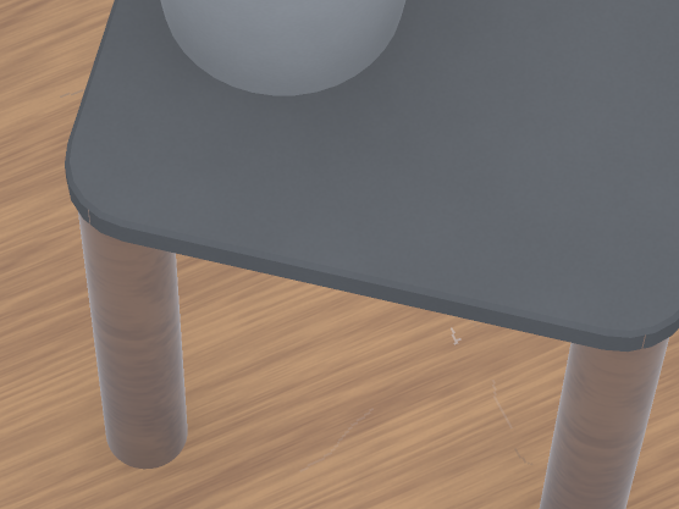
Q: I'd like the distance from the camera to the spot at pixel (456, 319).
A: 0.715 meters
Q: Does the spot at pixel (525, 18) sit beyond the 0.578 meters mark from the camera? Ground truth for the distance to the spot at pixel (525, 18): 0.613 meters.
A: yes
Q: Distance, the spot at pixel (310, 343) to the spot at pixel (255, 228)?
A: 0.124 meters
